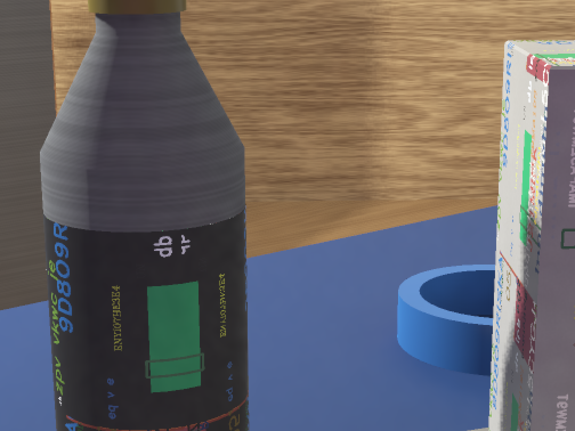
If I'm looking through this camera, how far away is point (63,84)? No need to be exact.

about 377 centimetres

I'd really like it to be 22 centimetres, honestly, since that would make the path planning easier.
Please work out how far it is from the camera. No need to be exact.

about 377 centimetres

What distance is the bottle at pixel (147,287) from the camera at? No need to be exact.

about 37 centimetres

